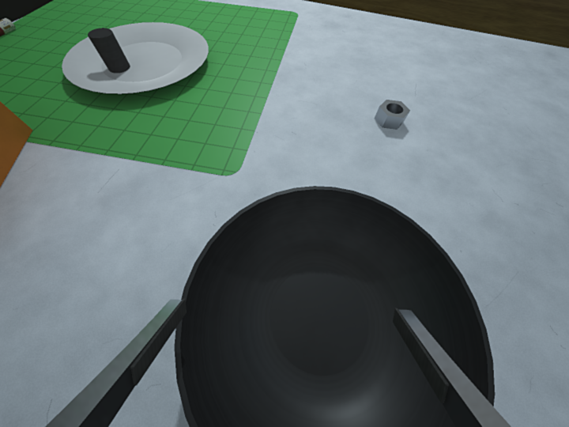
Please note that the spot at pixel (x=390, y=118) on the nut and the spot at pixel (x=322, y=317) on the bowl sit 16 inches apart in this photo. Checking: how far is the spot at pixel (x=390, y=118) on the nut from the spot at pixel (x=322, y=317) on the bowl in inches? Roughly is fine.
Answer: 16 inches
